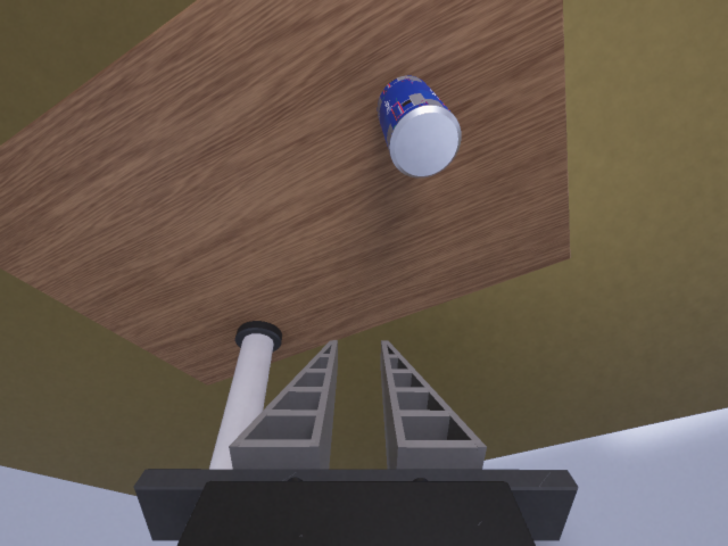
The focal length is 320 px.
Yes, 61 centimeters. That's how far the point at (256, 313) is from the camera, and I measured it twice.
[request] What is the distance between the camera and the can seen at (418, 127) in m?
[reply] The camera is 0.279 meters from the can seen at (418, 127).
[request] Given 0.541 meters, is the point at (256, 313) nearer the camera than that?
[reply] Nope
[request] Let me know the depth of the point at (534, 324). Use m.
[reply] The depth is 2.076 meters.
